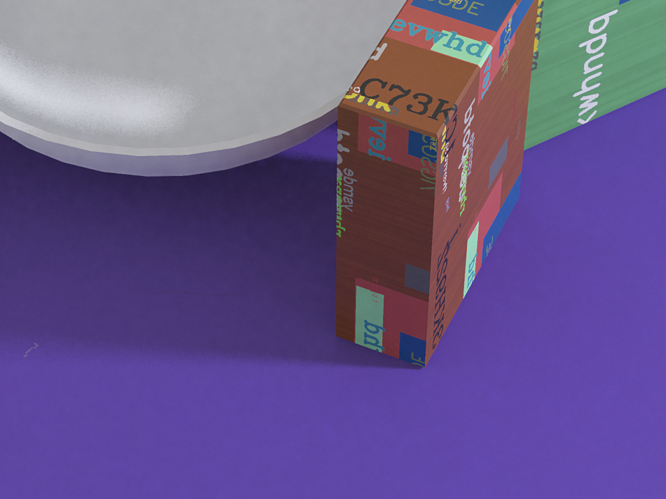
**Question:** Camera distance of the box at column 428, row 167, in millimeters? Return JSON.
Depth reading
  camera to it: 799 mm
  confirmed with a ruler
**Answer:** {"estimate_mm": 799}

